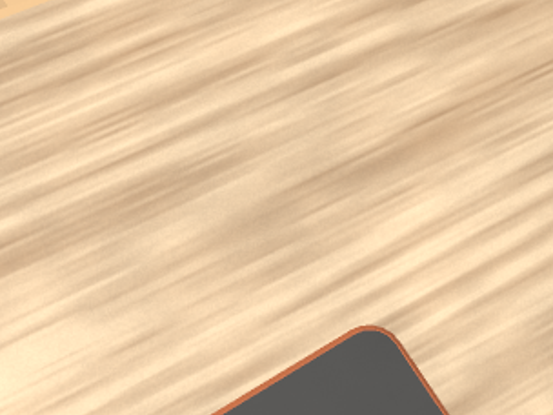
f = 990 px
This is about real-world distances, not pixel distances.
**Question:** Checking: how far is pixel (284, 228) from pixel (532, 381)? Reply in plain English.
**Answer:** approx 88 millimetres

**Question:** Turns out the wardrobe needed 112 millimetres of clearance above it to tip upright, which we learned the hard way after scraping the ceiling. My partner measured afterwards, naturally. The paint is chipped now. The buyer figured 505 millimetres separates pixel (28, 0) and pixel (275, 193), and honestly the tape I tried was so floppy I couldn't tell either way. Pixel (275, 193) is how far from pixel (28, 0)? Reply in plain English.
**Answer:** About 103 millimetres, straight-line.

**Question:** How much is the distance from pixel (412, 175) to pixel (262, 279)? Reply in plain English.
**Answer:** It comes to 59 millimetres.

